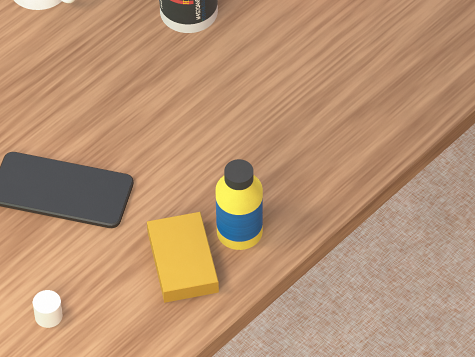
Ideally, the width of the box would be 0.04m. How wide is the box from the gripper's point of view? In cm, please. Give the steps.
Depth ≈ 228.5 cm
Endpoints: (155, 263), (210, 250)
Apparent size = √((210 − 155)² + (263 − 250)²) = 57 px
Focal length ≈ 2200 px
Actual size = depth × apparent size ÷ focal length = 228.5 × 57 ÷ 2200 = 5.9 cm
